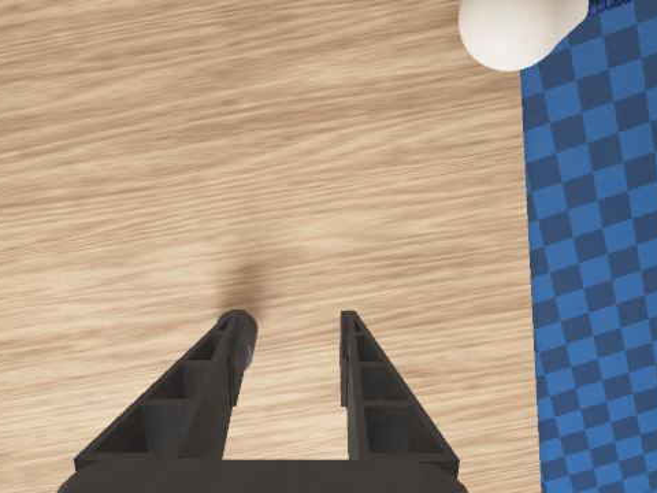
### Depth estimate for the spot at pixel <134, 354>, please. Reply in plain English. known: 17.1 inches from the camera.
That's given as 17.1 inches.

